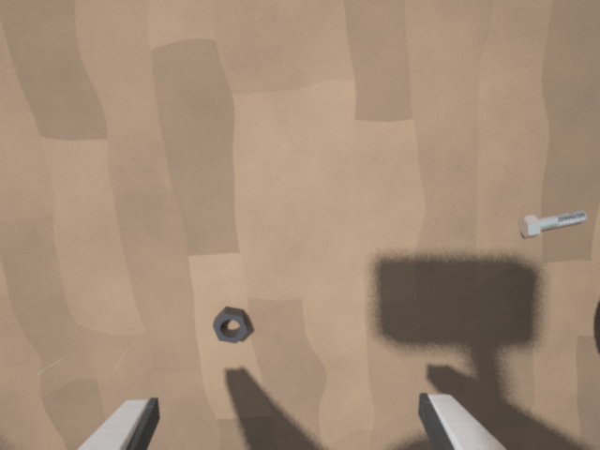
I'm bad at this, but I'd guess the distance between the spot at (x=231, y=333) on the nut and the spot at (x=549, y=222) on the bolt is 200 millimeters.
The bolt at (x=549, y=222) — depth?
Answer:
174 millimeters
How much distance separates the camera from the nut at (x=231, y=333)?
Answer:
185 millimeters
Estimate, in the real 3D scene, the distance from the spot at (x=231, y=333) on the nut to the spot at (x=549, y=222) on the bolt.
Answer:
137 millimeters
